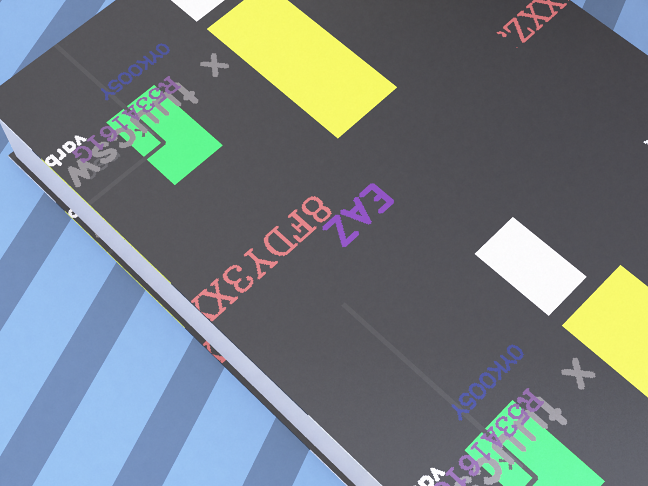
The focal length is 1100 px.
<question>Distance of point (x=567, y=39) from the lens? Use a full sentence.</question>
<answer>The range from the camera to point (x=567, y=39) is 305mm.</answer>
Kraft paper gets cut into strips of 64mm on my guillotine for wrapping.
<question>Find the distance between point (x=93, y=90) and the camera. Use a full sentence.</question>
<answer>Point (x=93, y=90) is at a depth of 298mm.</answer>
